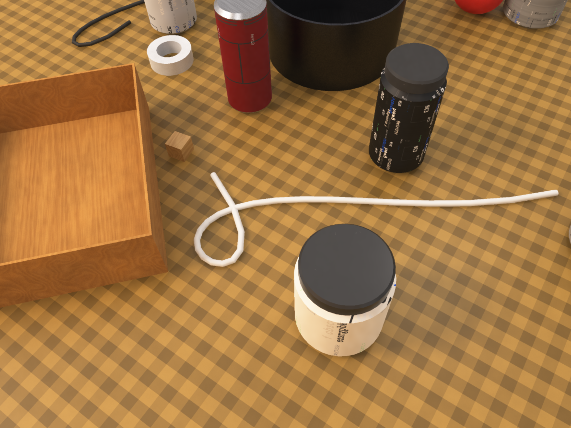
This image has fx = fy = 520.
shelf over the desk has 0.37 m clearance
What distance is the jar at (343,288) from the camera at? 0.375 m
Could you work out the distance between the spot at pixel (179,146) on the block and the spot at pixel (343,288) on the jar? 0.273 m
